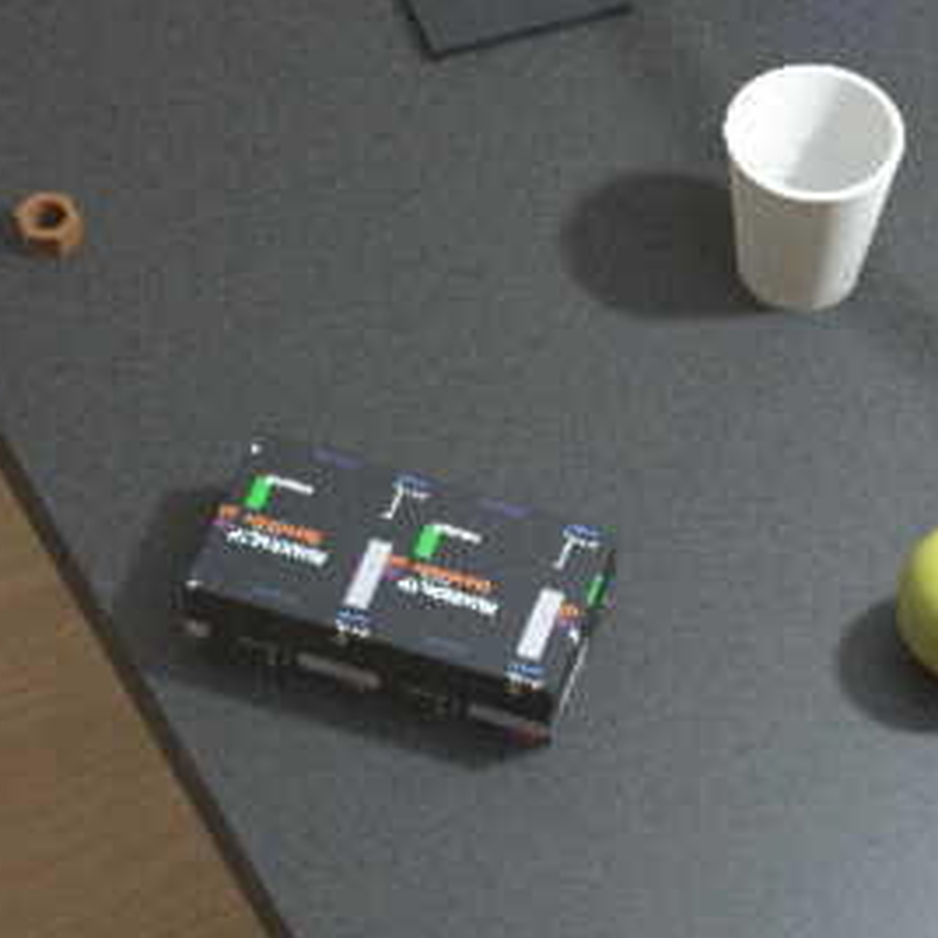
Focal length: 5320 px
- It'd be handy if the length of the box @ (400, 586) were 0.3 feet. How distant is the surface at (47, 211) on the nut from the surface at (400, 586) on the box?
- 0.9 feet
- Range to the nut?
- 7.7 feet
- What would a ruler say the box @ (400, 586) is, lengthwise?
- 0.5 feet
